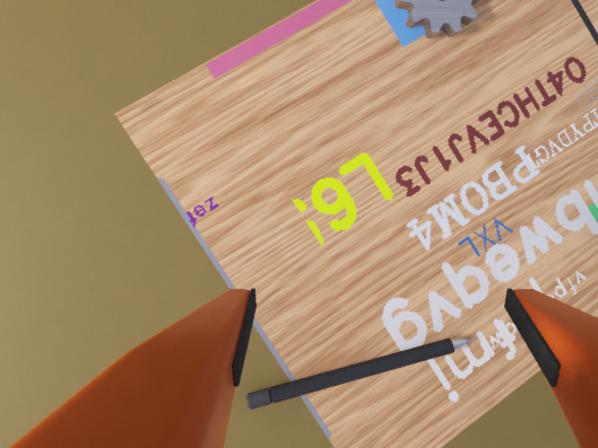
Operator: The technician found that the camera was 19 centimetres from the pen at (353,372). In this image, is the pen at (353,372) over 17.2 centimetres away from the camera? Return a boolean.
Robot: True
